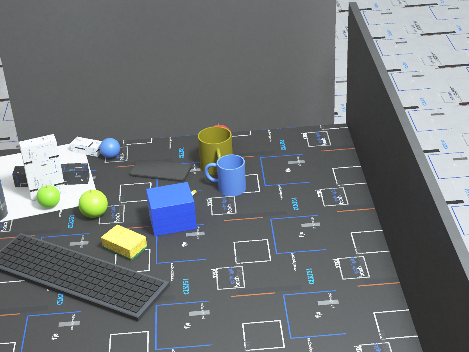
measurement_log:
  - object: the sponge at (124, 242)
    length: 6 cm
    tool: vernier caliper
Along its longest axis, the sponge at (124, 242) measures 6 cm.
